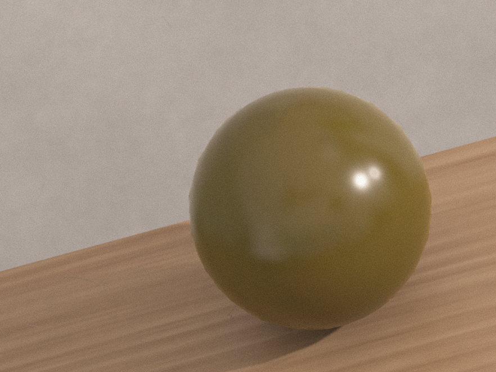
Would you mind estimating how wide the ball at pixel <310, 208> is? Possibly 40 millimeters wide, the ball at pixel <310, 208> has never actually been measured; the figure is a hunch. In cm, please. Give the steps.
Depth ≈ 64.4 cm
Edge pixels: (216, 129), (401, 286)
Apparent size = √((401 - 216)² + (286 - 129)²) = 243 px
Focal length ≈ 2800 px
Actual size = depth · apparent size / focal length = 64.4 · 243 / 2800 = 5.6 cm
